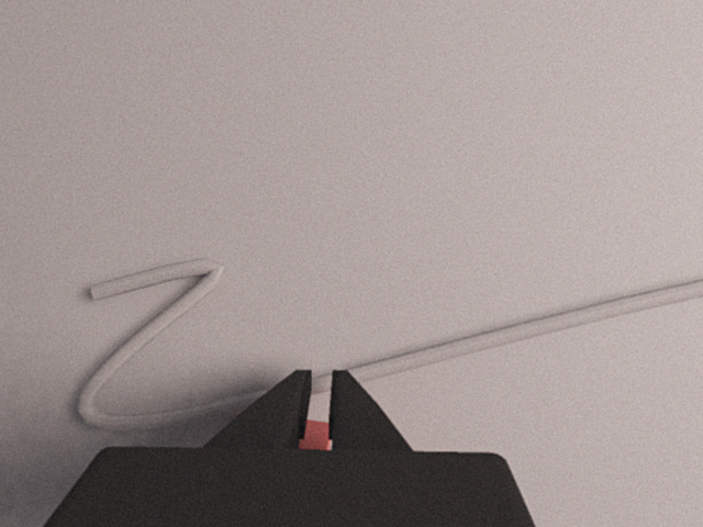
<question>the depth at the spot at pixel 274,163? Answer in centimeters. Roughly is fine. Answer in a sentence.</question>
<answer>It's 20 cm away.</answer>
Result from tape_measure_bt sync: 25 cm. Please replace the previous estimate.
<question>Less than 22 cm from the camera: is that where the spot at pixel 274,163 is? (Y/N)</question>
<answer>N</answer>
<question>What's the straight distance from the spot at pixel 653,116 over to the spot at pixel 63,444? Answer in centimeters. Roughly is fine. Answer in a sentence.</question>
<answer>It comes to 36 cm.</answer>
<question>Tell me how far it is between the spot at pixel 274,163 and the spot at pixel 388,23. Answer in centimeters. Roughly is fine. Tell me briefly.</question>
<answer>Straight line: 10 cm.</answer>
